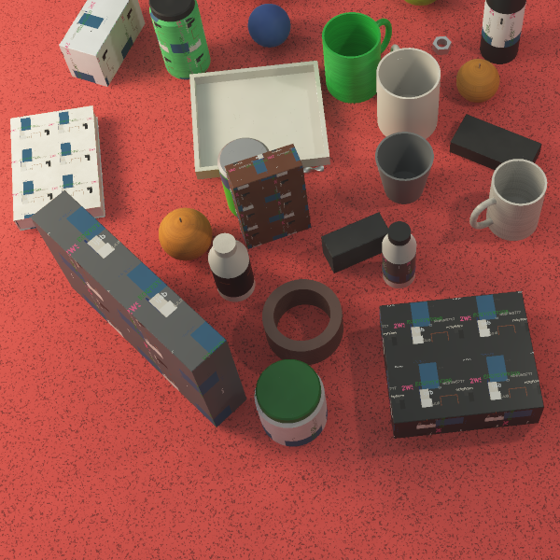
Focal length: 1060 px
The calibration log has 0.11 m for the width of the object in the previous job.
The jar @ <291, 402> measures 0.08 m across.
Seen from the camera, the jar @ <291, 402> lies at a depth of 1.29 m.
